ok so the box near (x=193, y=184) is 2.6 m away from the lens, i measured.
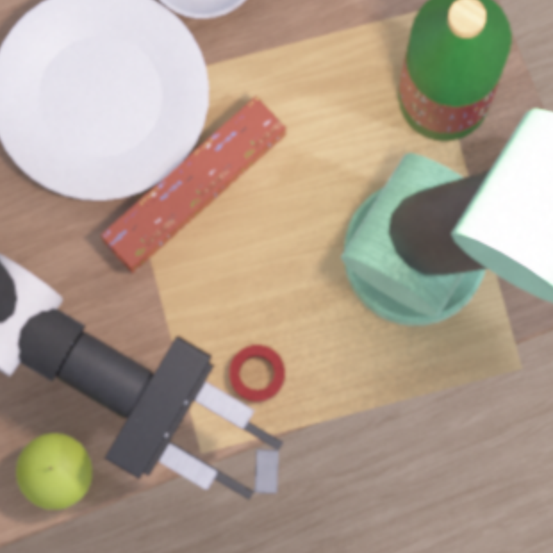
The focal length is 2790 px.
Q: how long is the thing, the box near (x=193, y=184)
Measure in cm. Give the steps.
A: Depth ≈ 260.0 cm (your figure)
Edges: (116, 254), (271, 114)
Size in the image = √((271 − 116)² + (254 − 114)²) = 209 px
Real size = depth × size in the image ÷ focal length = 260.0 × 209 ÷ 2790 = 19.5 cm
